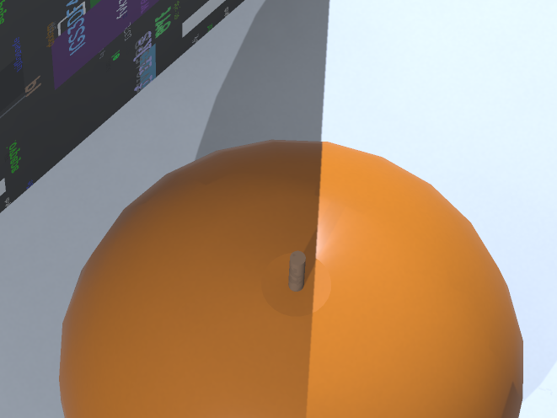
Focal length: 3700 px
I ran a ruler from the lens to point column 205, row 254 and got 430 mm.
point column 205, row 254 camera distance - 430 mm
